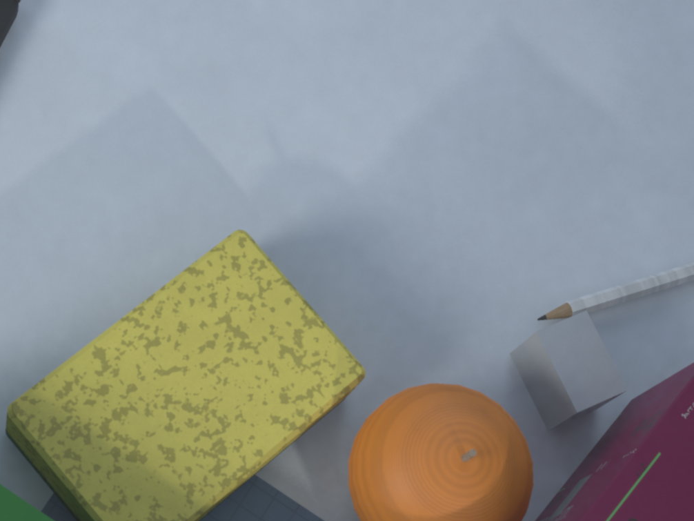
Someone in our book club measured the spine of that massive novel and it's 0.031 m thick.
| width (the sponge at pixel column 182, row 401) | 0.074 m. |
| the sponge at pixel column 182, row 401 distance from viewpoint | 0.577 m. |
